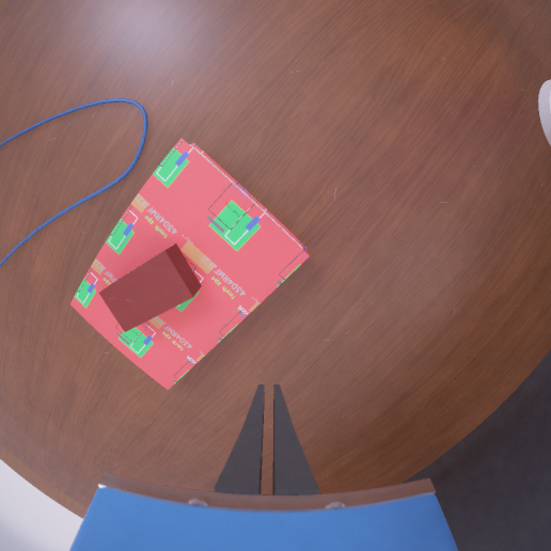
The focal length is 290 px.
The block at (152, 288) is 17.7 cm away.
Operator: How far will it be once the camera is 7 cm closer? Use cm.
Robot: 10.7
